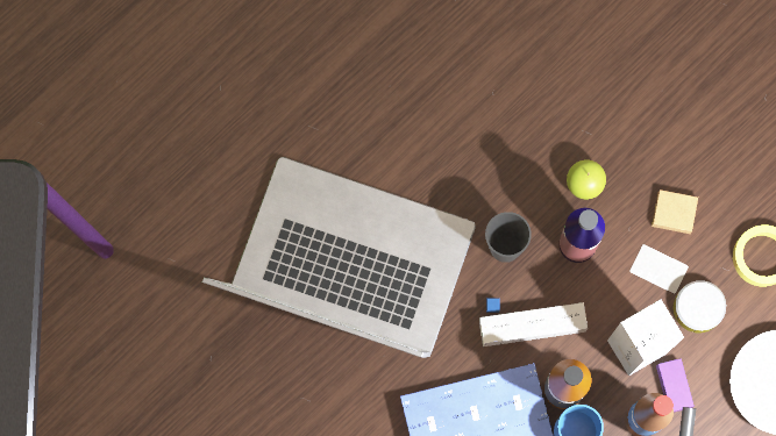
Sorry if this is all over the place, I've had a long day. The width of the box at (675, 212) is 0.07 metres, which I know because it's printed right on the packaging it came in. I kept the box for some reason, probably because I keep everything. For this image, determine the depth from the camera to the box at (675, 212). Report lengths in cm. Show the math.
Physical size ≈ 7.0 cm (as stated)
Opposite edges: (655, 208), (693, 215)
Size in the image = √((693 − 655)² + (215 − 208)²) = 39 px
Focal length ≈ 1450 px
Distance from the camera = focal length × physical size ÷ size in the image = 1450 × 7.0 ÷ 39 = 260.3 cm
